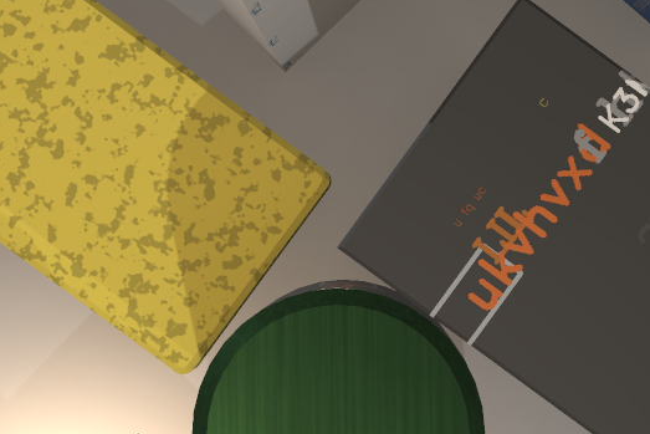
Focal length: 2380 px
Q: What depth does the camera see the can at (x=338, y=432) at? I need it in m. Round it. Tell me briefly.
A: It's about 0.6 metres away.
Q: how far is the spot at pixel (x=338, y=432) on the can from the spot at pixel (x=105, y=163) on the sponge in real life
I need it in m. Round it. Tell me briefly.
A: Around 0.13 metres.
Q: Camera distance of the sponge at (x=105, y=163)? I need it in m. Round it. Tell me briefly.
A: I'd estimate 0.68 metres.
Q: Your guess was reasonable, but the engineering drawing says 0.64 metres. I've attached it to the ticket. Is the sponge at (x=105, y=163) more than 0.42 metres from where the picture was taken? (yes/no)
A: Yes.
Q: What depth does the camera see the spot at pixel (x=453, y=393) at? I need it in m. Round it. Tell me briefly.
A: Depth: 0.56 metres.
